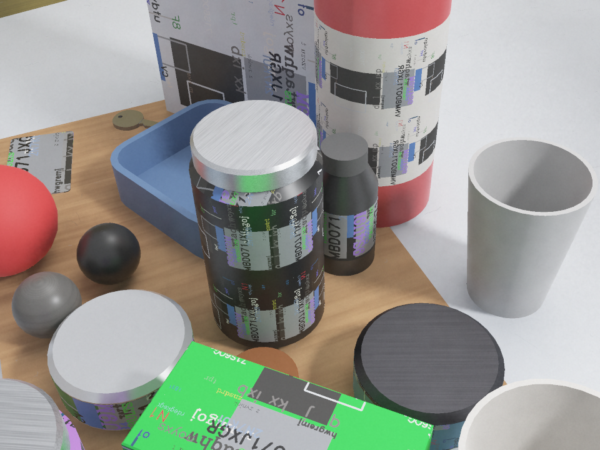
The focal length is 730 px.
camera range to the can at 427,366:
40.9 cm
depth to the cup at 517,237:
42.2 cm
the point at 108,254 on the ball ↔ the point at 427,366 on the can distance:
21.9 cm
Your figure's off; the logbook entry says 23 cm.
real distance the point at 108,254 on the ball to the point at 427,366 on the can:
23 cm
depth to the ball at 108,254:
50.6 cm
